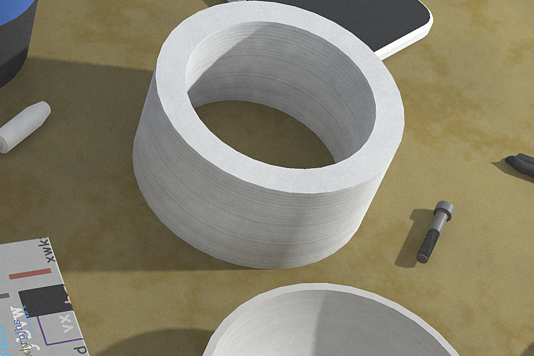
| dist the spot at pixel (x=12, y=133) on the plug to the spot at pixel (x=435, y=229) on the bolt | 17 centimeters |
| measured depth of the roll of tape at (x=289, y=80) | 64 centimeters |
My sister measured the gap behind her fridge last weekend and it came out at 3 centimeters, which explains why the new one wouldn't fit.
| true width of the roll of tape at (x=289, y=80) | 10 centimeters |
